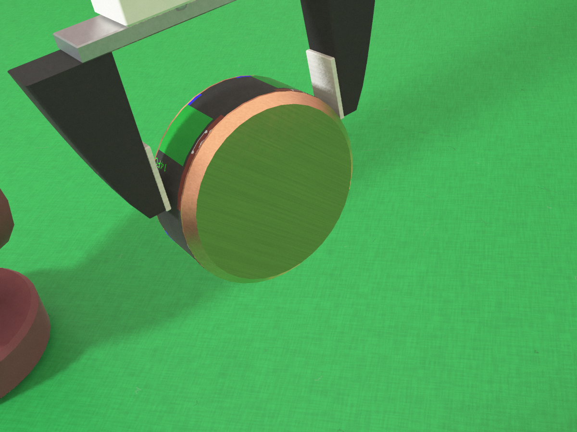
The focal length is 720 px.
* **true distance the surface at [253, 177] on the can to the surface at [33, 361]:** 31.2 cm
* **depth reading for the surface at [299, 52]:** 90.1 cm
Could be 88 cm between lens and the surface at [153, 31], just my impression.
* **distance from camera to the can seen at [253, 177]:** 28.4 cm
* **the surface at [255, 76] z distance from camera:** 30.1 cm
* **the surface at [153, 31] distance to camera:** 24.3 cm
